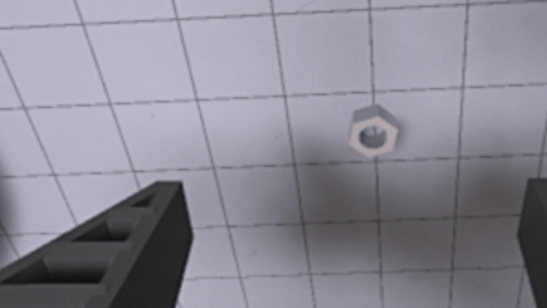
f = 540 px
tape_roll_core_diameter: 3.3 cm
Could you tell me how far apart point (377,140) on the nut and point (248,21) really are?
5.1 cm.
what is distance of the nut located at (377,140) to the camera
15.7 cm.
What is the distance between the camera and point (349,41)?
14.2 cm.
